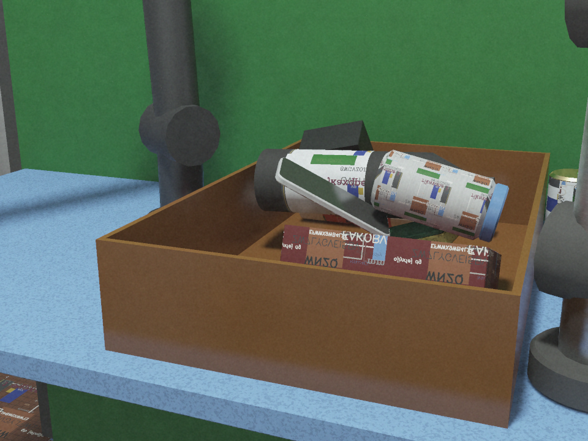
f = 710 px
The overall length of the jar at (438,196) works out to 14.3 centimetres.
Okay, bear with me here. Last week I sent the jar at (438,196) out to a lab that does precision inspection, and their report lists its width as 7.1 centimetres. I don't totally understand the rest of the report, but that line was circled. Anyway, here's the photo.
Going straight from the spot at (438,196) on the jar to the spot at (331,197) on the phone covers 12.3 centimetres.
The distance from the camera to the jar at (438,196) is 79.8 centimetres.
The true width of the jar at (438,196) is 7.1 centimetres.
